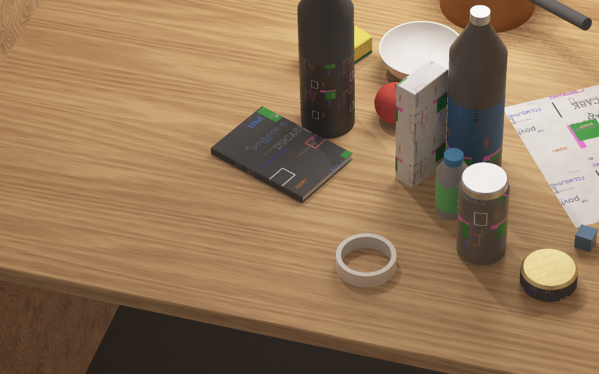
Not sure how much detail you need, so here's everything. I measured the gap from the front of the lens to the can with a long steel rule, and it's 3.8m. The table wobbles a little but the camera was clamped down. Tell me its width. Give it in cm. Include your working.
Distance from the camera = 380.0 cm (given)
Opposite edges: (520, 272), (577, 278)
Size in the image = √((577 − 520)² + (278 − 272)²) = 57 px
Focal length ≈ 2070 px
Physical size = distance from the camera × size in the image ÷ focal length = 380.0 × 57 ÷ 2070 = 10.5 cm
